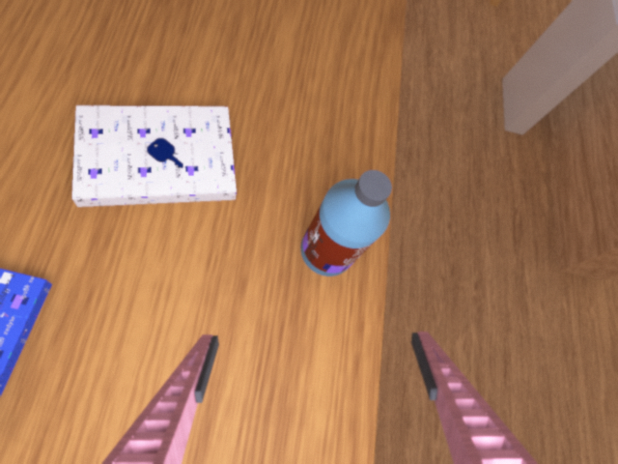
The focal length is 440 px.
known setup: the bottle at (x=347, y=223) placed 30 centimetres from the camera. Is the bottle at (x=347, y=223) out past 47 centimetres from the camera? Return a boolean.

False

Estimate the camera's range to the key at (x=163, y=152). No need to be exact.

Approximately 38 centimetres

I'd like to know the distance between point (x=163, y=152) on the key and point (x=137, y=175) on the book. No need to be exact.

Approximately 3 centimetres

